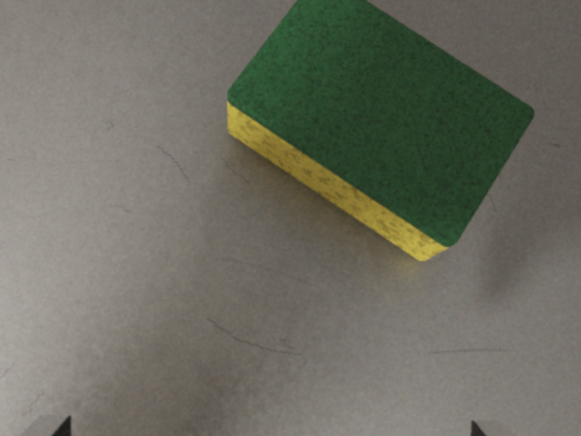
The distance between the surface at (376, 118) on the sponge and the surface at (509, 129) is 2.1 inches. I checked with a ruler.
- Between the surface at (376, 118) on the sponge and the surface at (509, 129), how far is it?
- The answer is 2.1 inches.
